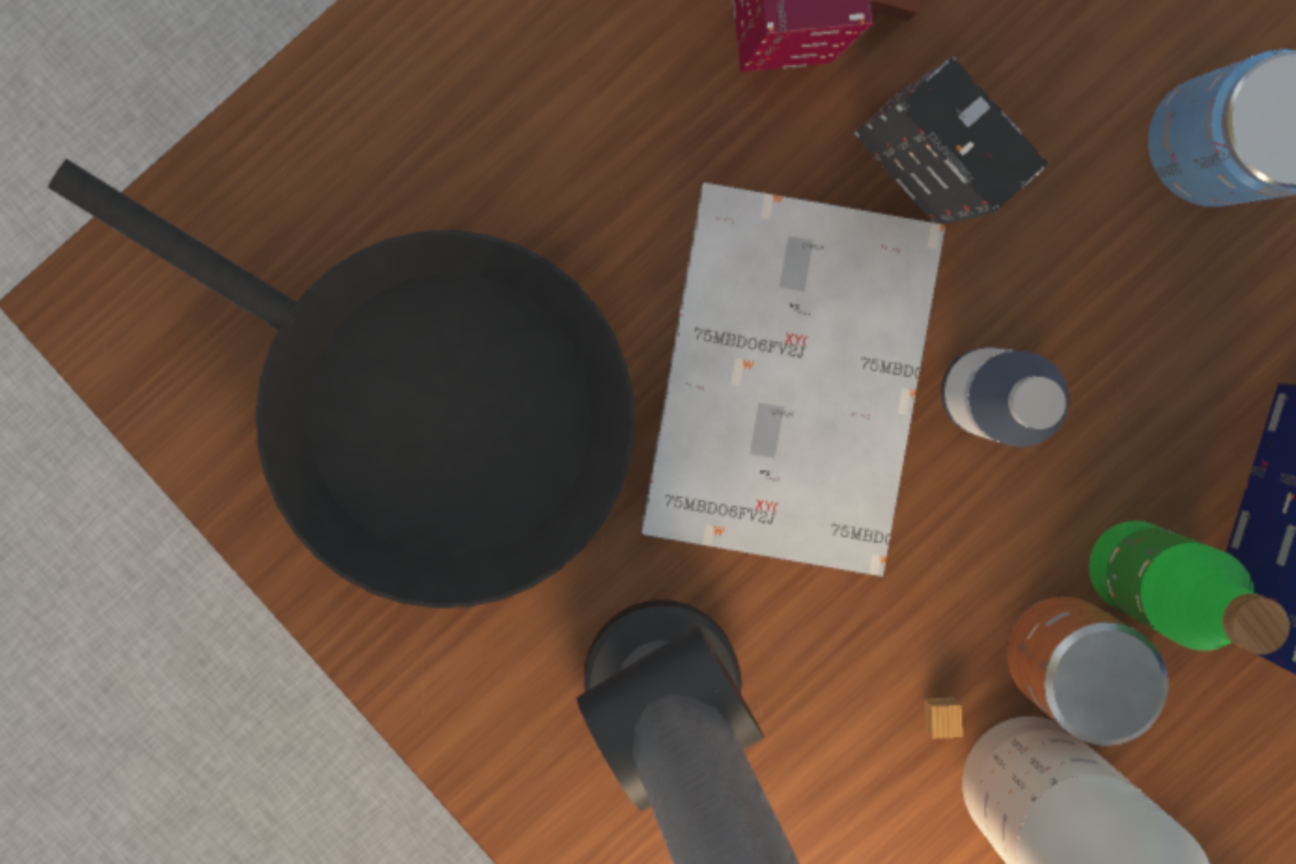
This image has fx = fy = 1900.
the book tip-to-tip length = 23 centimeters
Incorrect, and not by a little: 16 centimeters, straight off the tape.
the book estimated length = 16 centimeters
